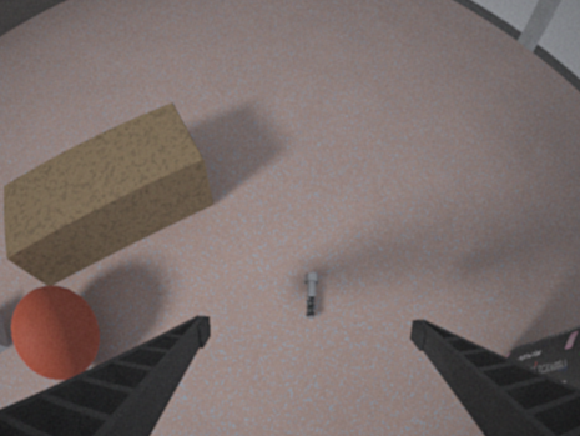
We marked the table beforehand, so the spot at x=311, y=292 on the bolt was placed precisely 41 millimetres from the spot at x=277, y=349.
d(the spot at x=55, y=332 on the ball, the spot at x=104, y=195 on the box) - 83 millimetres
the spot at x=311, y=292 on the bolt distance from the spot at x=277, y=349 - 41 millimetres
